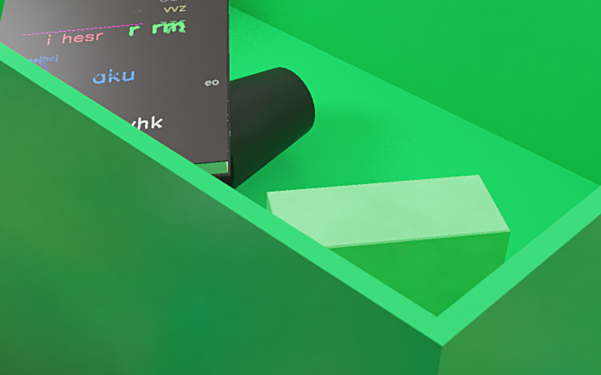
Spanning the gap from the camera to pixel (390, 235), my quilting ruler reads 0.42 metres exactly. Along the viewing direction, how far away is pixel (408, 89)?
0.637 metres
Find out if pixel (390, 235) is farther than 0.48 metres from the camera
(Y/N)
N
